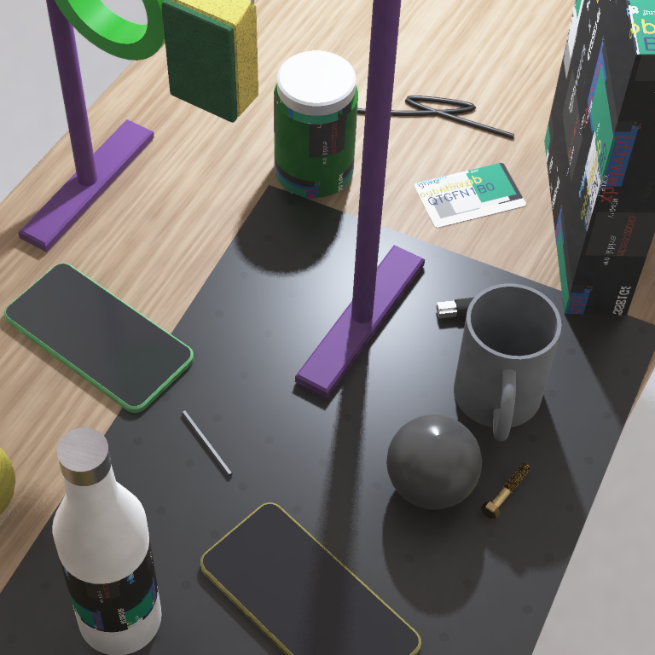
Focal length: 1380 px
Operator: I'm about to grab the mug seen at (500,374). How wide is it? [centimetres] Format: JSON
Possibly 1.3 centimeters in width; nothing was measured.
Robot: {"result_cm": 6.7}
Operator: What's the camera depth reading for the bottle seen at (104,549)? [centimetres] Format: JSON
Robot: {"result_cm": 85.5}
